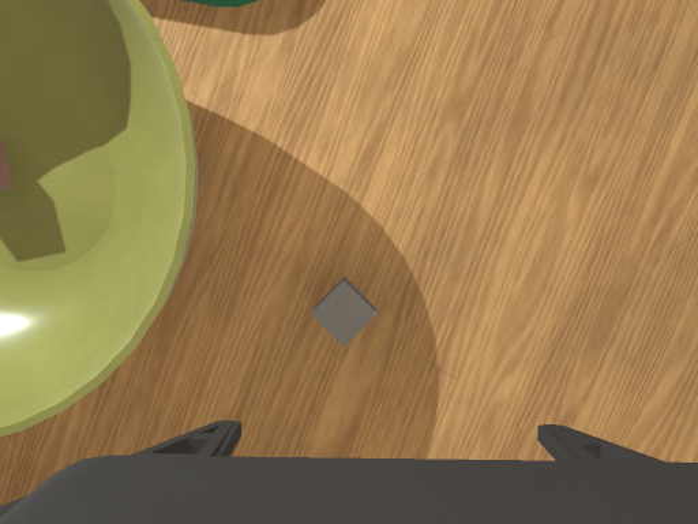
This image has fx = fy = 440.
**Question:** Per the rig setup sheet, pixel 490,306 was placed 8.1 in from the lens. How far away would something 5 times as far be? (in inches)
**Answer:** 40.5 in

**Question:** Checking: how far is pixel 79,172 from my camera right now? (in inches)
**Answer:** 7.9 in

